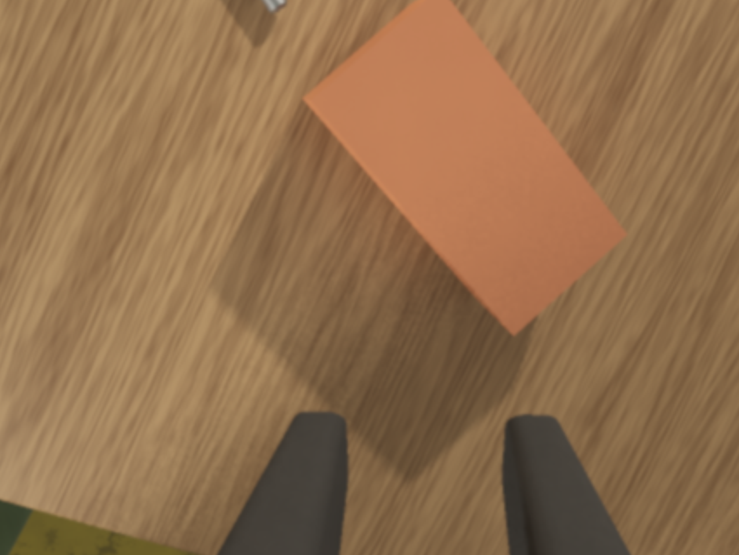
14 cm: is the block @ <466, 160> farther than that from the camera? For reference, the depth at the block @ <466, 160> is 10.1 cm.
No
